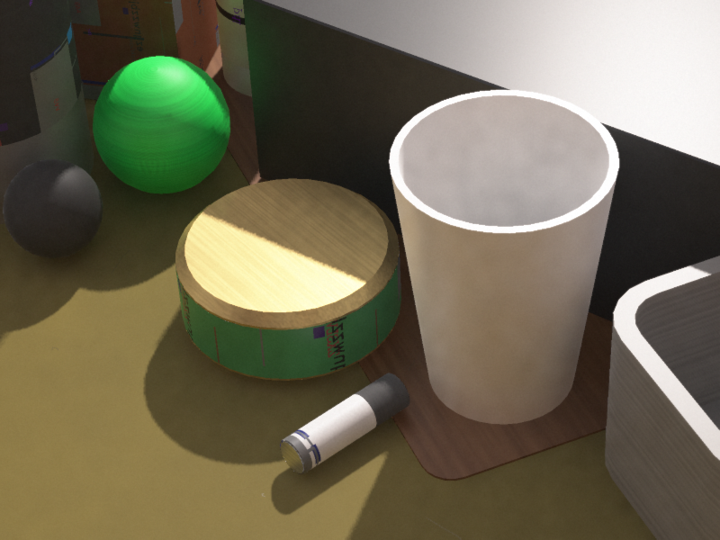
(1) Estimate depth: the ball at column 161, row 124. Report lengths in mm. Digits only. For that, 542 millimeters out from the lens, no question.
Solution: 542
